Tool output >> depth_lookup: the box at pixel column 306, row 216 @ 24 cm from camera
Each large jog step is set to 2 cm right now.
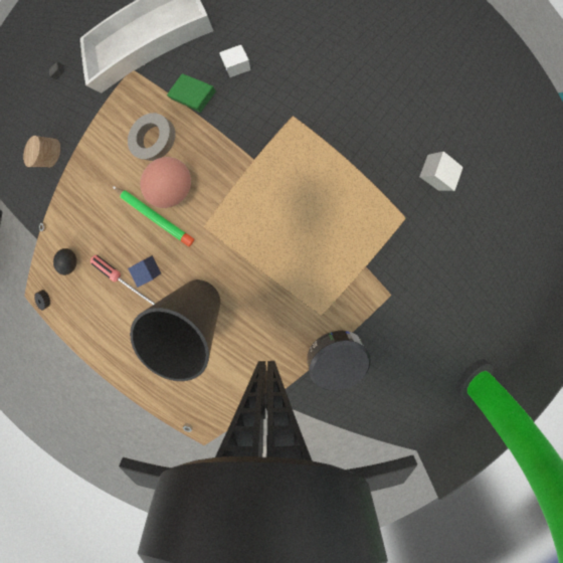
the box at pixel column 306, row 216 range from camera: 24 cm.
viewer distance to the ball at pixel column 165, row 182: 21 cm.
